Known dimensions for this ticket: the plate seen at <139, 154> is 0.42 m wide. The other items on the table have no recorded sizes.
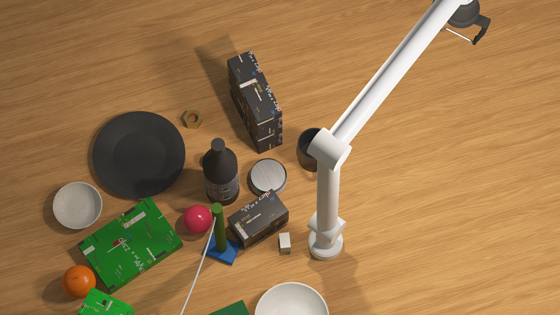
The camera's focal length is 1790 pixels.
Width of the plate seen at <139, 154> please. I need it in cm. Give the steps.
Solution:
Real size ≈ 42.0 cm (your figure)
There's nothing to calculate: the width is 42.0 cm.
